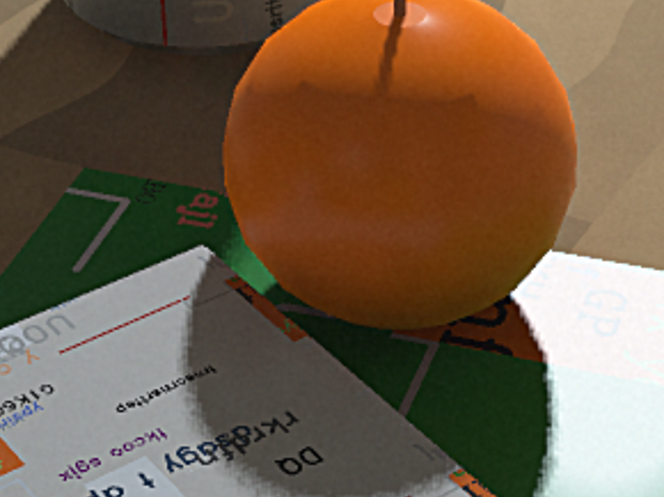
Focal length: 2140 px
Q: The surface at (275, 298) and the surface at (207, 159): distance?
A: 6 cm
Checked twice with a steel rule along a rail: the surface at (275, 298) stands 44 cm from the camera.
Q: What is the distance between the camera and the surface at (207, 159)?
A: 48.7 cm
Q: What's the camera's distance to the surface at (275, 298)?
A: 44 cm
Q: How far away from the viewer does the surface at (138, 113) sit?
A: 50.3 cm
